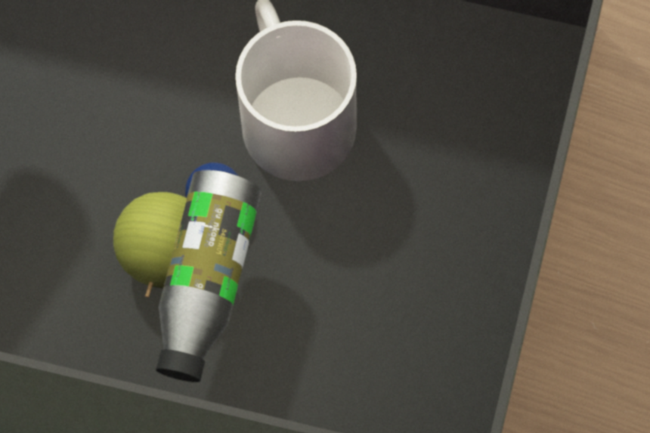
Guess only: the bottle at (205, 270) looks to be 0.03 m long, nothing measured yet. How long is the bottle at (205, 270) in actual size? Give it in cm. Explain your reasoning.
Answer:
Distance ≈ 151.8 cm
Edges: (176, 379), (229, 174)
Size in the image = √((229 - 176)² + (379 - 174)²) = 212 px
Focal length ≈ 2340 px
Physical size = distance · size in the image / focal length = 151.8 · 212 / 2340 = 13.8 cm
